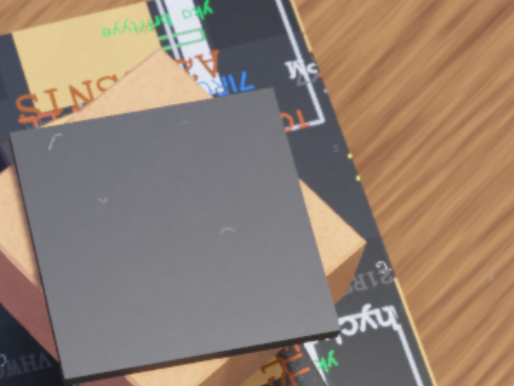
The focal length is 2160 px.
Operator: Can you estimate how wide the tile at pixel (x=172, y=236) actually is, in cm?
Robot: 5.7 cm
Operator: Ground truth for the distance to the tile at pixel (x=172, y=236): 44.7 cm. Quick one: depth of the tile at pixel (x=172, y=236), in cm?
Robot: 44.7 cm
